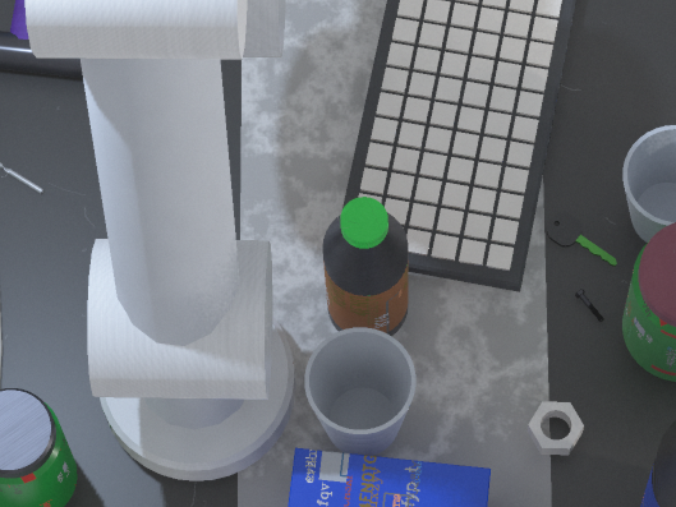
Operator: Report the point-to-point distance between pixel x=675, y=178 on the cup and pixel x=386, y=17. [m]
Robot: Around 0.23 m.
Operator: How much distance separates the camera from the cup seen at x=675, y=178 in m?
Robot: Around 2.04 m.
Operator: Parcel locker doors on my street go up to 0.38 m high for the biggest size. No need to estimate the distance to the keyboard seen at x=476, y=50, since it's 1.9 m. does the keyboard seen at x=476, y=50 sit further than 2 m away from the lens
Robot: No.
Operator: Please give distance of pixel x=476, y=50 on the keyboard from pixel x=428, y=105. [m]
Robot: Around 0.05 m.
